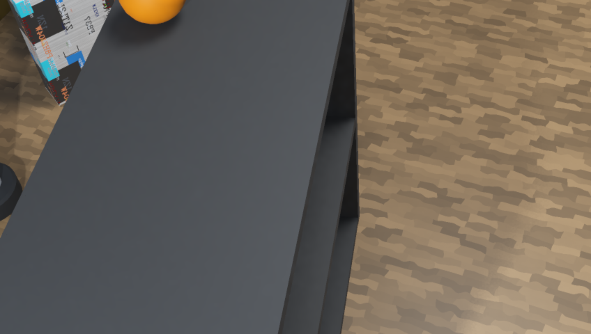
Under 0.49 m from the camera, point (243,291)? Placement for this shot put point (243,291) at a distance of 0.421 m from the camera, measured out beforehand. yes
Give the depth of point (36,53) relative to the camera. 0.884 m
